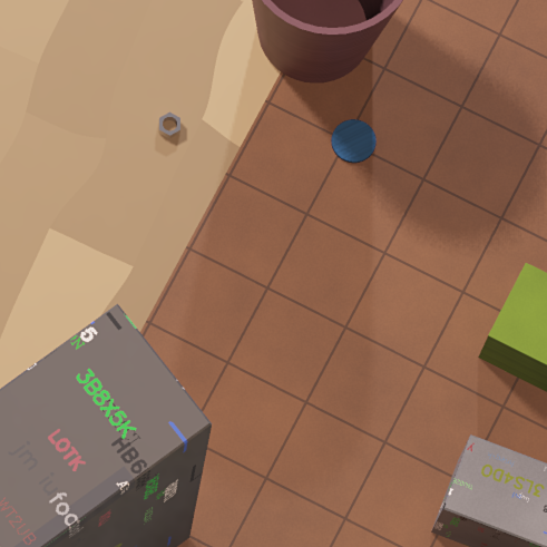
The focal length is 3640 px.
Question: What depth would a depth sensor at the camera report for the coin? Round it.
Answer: About 163 cm.

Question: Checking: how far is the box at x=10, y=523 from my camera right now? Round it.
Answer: About 138 cm.

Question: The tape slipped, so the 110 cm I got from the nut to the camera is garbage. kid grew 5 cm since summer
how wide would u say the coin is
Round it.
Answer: About 2 cm.

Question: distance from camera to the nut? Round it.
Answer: About 163 cm.

